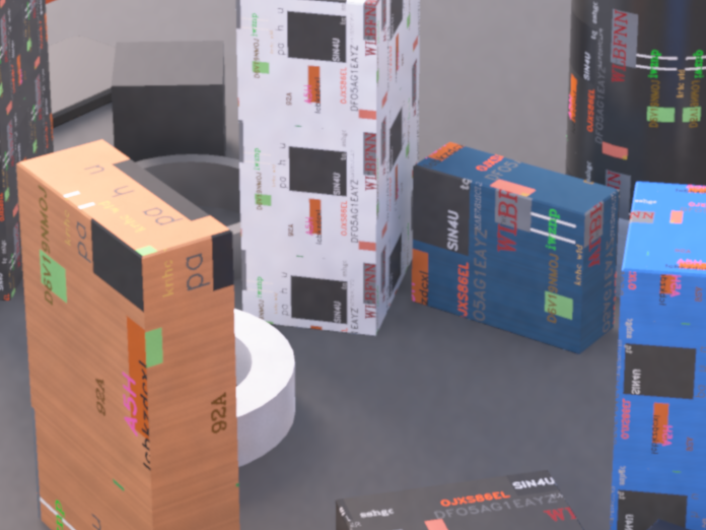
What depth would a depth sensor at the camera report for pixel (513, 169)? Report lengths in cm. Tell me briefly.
I'd estimate 125.2 cm.
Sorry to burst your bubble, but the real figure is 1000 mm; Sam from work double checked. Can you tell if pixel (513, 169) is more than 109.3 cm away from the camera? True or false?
false
